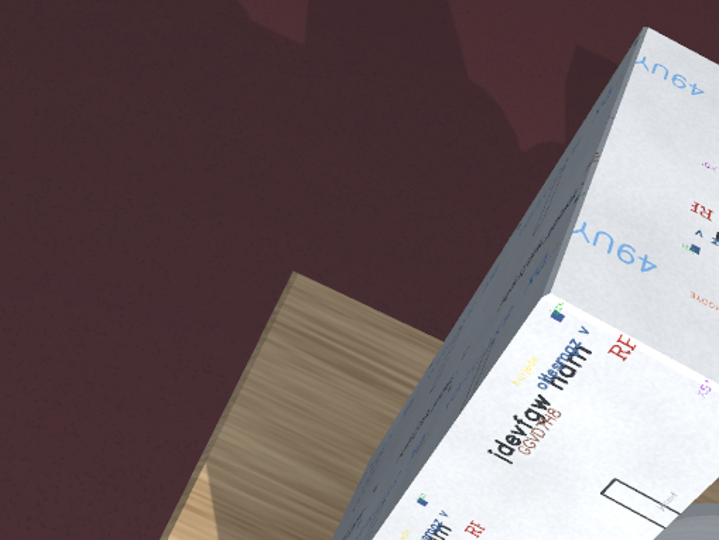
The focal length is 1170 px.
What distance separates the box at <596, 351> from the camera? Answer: 17.6 cm
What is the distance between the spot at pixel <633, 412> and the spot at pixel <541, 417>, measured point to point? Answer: 1.5 cm
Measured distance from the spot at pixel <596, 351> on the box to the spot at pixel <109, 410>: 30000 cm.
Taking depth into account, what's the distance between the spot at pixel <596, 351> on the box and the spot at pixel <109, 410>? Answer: I think there's been a mix-up: it looks like 131.3 cm, not 30000 cm.
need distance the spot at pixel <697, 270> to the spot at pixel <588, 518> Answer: 4.6 cm
